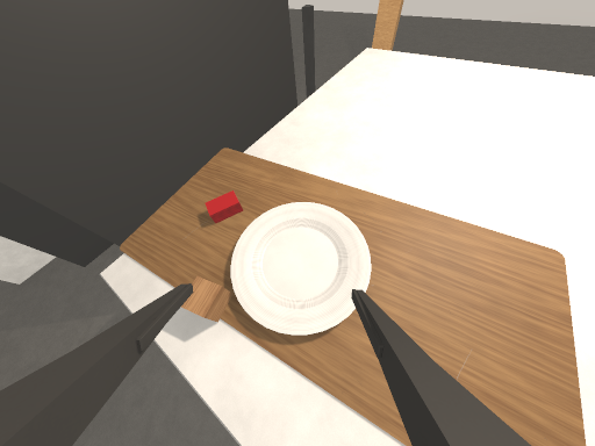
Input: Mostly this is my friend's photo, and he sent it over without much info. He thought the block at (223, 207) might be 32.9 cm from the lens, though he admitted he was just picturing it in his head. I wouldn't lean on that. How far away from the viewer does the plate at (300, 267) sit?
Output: roughly 25.1 cm
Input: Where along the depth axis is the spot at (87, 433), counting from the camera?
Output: roughly 83.8 cm
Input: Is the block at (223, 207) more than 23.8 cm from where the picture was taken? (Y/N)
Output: Y
